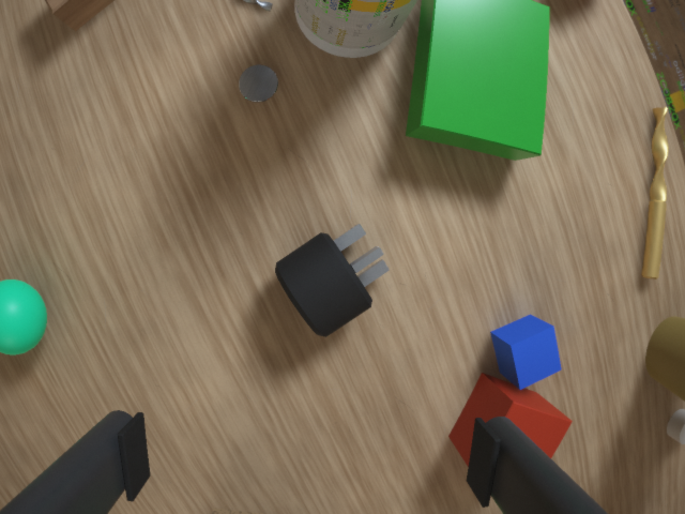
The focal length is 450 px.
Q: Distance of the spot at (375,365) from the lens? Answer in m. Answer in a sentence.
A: I'd estimate 0.249 metres.
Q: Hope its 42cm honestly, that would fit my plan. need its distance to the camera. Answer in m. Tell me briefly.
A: Close to 0.249 metres.
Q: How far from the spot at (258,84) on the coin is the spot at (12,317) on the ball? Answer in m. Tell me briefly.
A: Approximately 0.179 metres.
